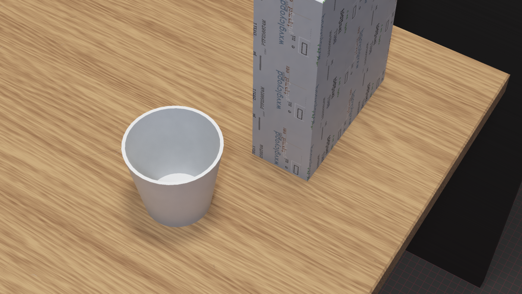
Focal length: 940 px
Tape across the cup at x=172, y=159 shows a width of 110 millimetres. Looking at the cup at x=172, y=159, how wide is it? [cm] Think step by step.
Actual size = 11.0 cm (as stated)
No estimate is needed, so the answer is 11.0 cm.
